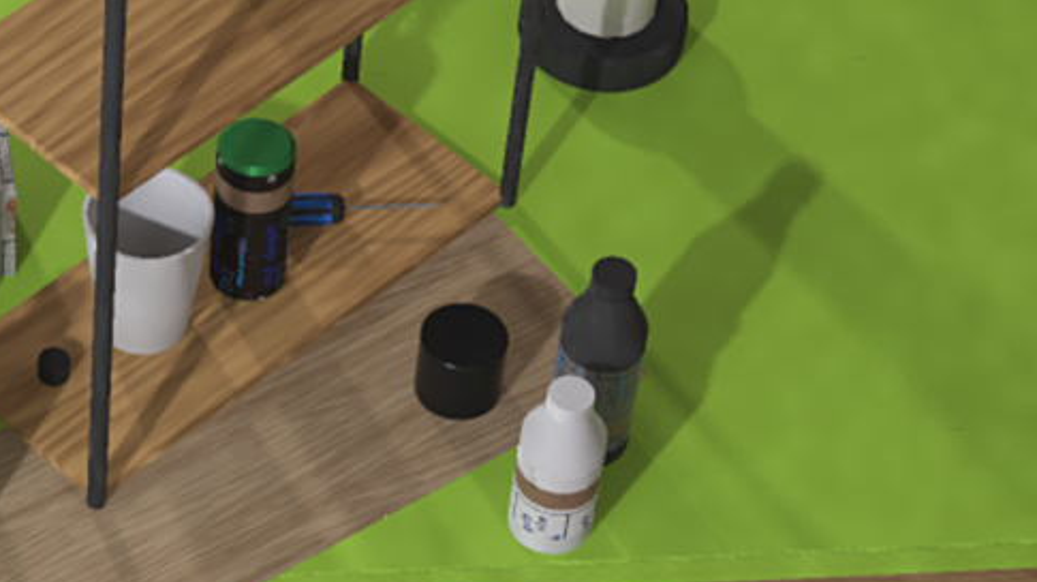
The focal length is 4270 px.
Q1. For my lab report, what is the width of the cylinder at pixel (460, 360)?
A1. 0.2ft.

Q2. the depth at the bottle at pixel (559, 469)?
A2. 9ft.

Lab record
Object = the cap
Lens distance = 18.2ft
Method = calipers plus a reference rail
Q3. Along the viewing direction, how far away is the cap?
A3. 18.2ft.

